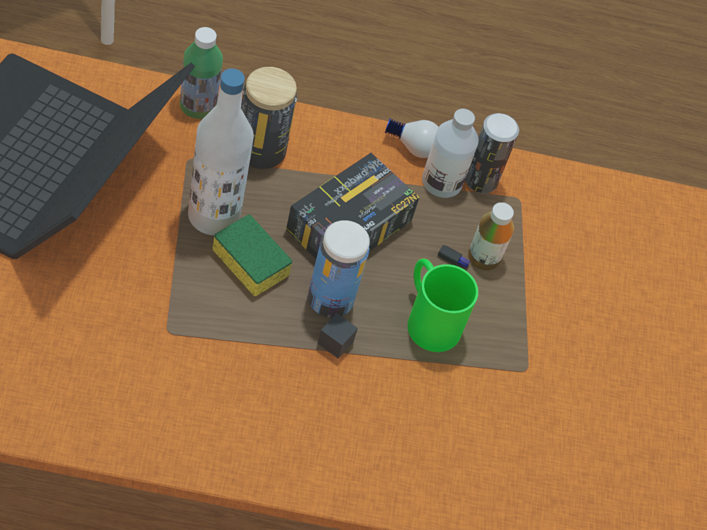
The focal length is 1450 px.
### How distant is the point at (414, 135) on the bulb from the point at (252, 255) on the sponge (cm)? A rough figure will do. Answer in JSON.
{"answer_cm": 33}

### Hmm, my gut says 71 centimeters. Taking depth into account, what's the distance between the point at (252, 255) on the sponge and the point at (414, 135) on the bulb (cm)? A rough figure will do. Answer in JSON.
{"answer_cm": 33}

